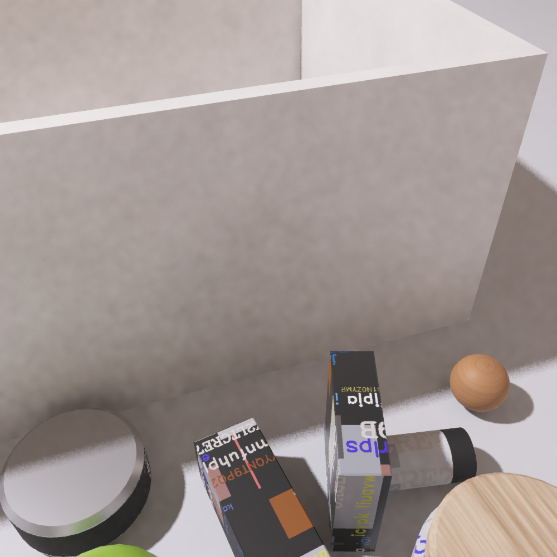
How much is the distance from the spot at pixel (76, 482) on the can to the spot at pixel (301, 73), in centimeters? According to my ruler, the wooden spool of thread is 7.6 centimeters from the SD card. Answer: 54.4 centimeters
